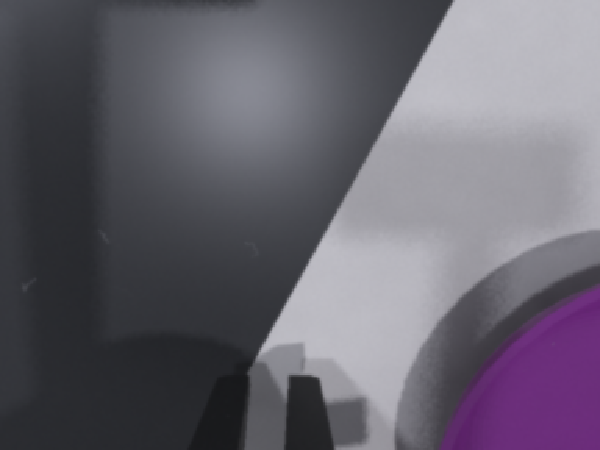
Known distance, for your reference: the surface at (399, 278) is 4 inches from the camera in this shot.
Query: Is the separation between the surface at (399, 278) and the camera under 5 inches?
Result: Yes
